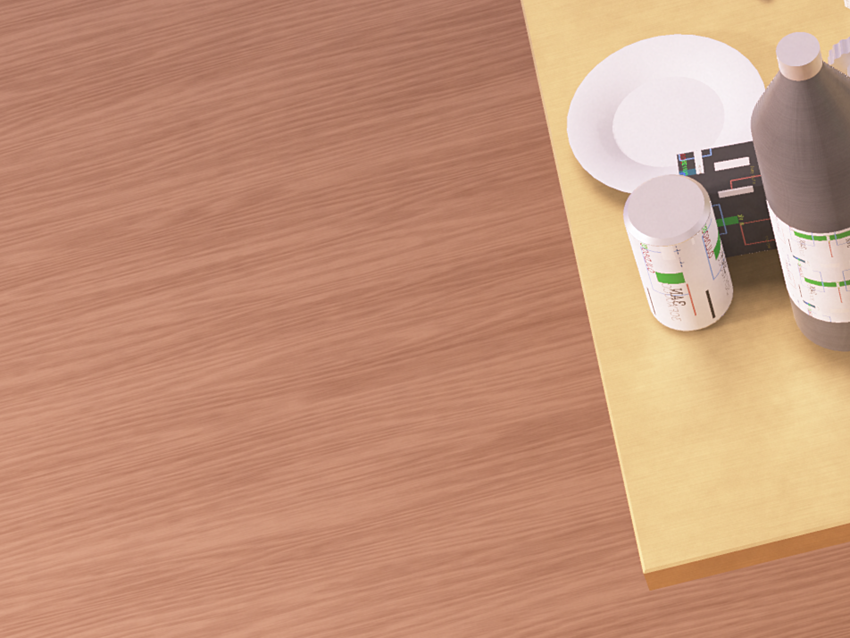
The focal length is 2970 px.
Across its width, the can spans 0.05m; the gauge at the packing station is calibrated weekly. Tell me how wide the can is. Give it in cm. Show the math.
Actual size = 5.0 cm (from the question)
So the width is 5.0 cm.
